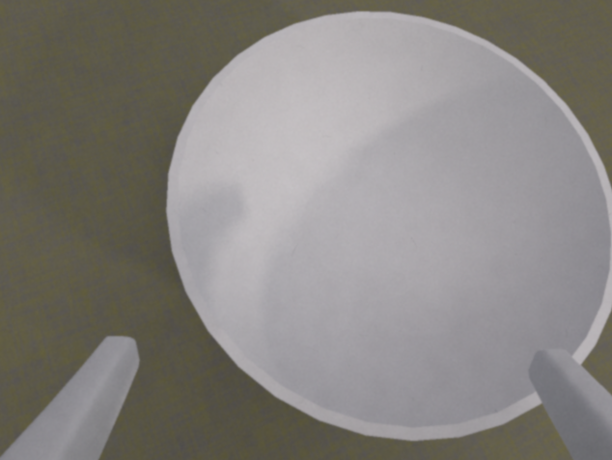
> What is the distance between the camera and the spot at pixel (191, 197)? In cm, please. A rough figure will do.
around 13 cm
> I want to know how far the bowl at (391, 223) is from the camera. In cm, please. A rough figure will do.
around 17 cm
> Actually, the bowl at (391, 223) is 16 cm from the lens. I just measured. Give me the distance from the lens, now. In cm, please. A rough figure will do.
16 cm
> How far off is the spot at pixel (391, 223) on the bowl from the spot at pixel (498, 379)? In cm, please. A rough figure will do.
around 7 cm
